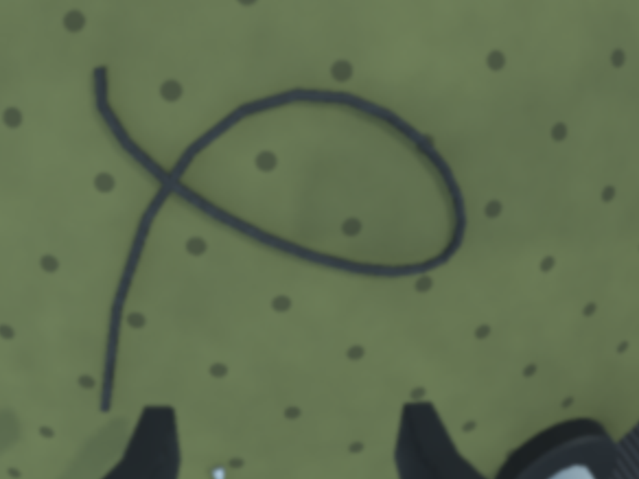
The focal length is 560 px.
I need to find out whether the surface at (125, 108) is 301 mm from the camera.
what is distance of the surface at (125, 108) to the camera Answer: 207 mm
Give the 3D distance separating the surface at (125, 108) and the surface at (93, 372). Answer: 134 mm
